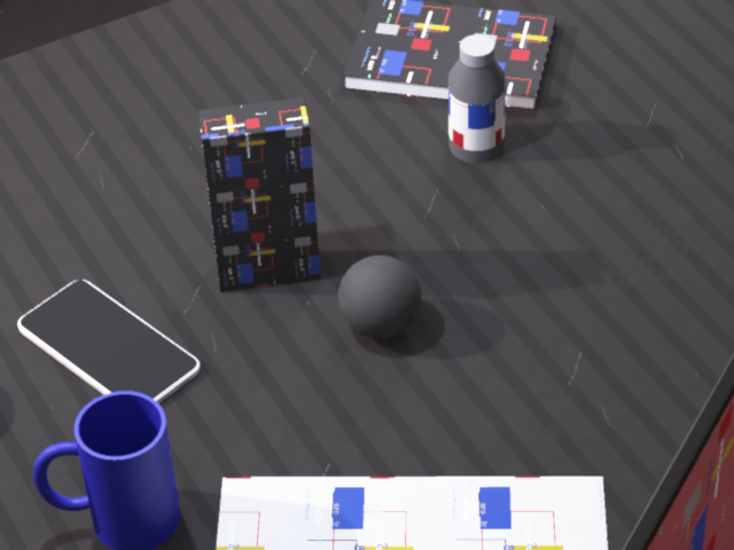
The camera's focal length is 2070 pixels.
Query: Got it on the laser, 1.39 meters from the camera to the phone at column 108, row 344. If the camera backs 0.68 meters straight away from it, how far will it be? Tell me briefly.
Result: It works out to 2.07 meters.
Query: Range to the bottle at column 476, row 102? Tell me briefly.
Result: The distance between the lens and the bottle at column 476, row 102 is 1.48 meters.
